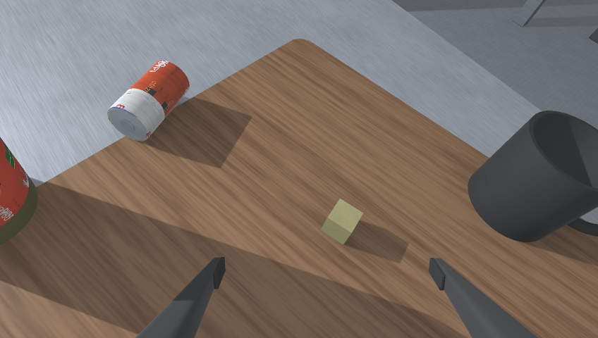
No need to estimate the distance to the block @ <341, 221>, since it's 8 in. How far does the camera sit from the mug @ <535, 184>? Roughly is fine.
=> 8 in.
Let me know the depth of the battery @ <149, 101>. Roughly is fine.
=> 8 in.
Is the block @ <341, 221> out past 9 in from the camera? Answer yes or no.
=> No.
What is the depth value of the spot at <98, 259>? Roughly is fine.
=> 7 in.
